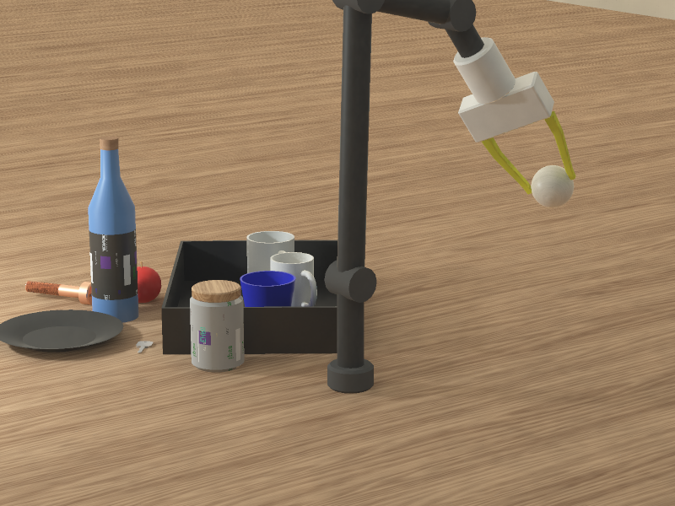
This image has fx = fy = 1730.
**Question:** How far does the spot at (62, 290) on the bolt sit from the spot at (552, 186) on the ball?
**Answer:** Approx. 0.85 m

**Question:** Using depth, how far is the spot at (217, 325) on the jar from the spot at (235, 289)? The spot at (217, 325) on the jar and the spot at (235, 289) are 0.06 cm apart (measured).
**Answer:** It looks closer to 0.06 m, so I'd double-check that 0.06 cm.

